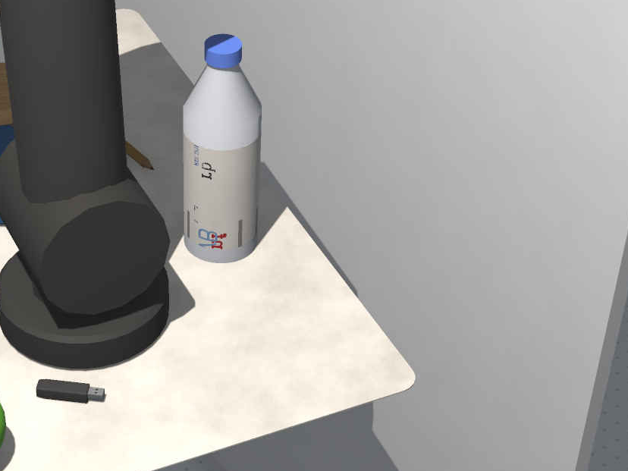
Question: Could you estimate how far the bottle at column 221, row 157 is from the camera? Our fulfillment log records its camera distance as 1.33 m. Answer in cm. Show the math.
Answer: Distance from the camera ≈ 133.0 cm (from the question)
So the depth is 133.0 cm.
